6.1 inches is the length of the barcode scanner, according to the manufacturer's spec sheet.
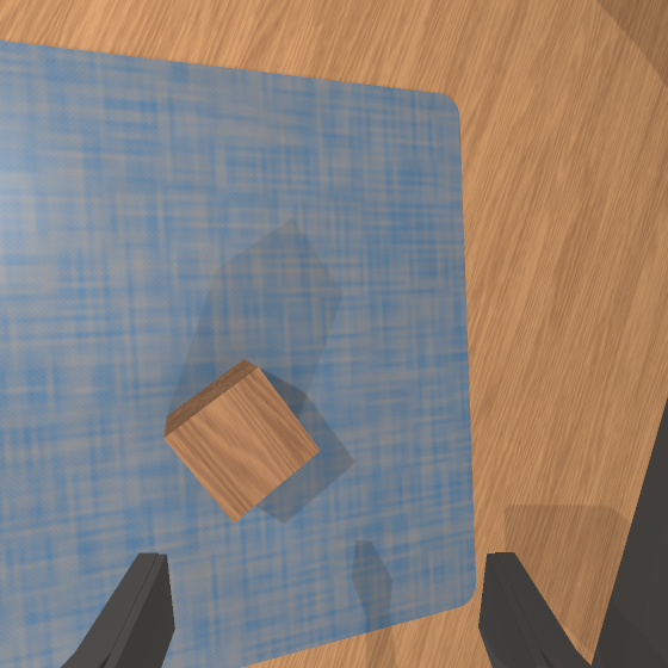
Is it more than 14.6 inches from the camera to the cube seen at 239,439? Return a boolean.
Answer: False
